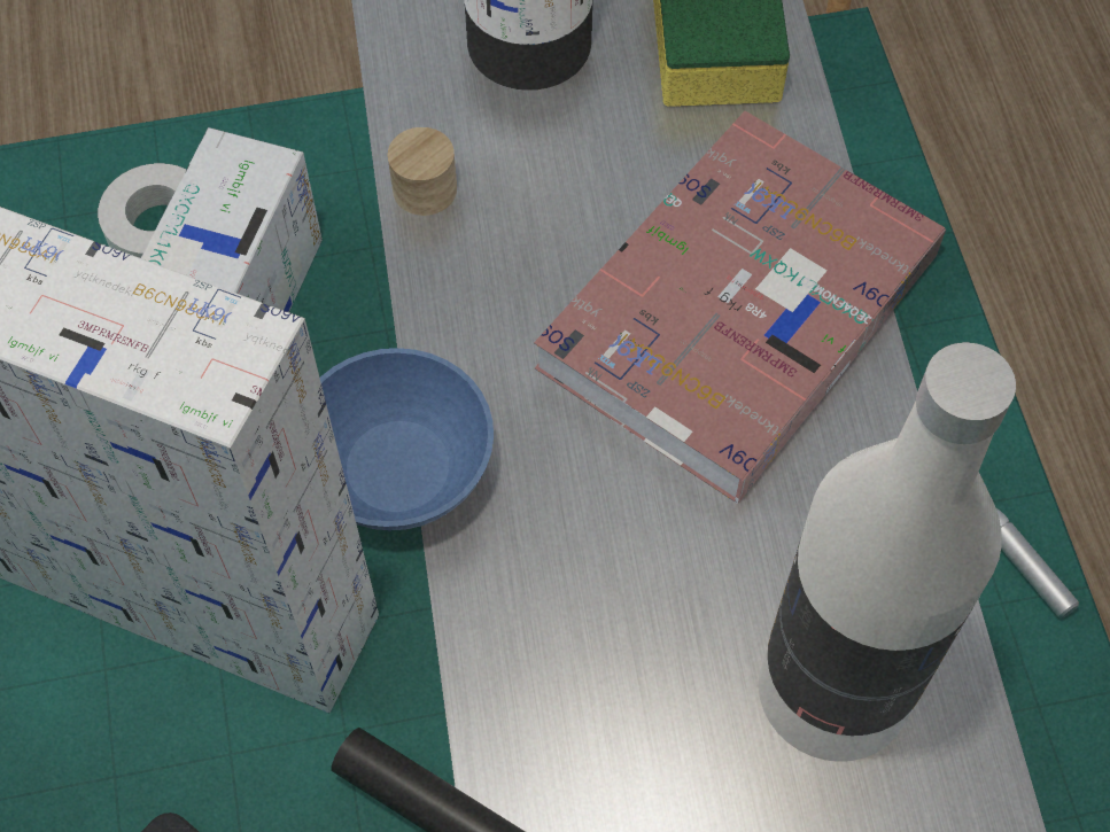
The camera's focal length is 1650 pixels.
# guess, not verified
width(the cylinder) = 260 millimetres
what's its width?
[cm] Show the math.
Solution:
Depth ≈ 92.3 cm
Edges: (390, 174), (454, 168)
Size in pixels = √((454 - 390)² + (174 - 168)²) = 64 px
Actual size = depth × size in pixels / focal length = 92.3 × 64 / 1650 = 3.6 cm
